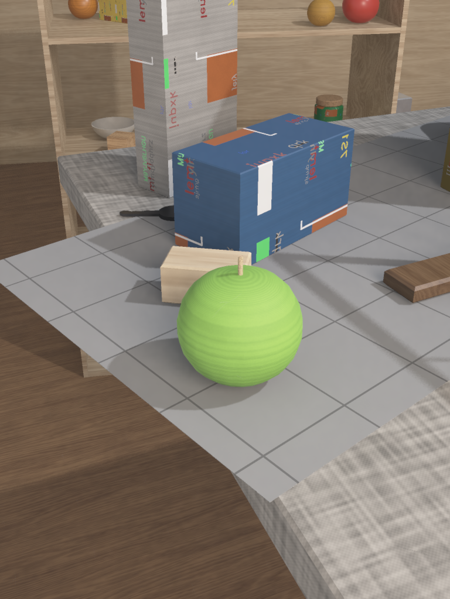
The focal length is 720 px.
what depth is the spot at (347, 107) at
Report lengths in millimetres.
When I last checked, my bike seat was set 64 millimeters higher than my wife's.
1983 millimeters.
